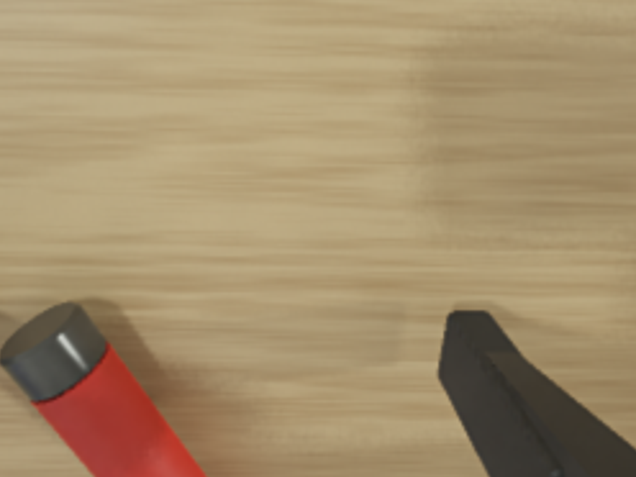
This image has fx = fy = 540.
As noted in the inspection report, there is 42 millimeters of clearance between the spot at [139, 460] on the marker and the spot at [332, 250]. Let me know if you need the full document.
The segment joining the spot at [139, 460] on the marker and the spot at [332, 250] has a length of 42 millimeters.
